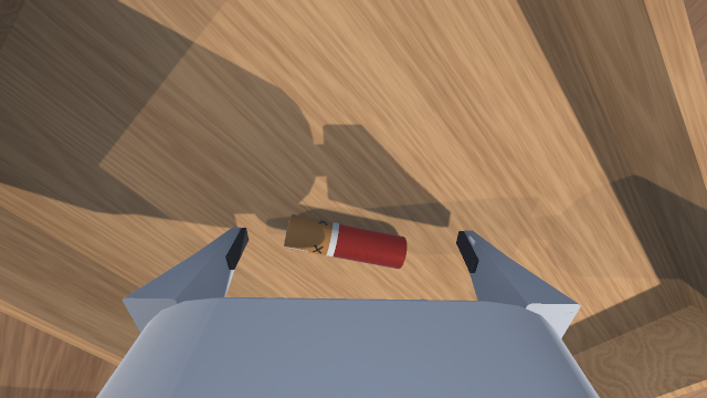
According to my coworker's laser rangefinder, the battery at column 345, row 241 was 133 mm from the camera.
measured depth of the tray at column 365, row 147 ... 127 mm.
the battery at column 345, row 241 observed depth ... 133 mm.
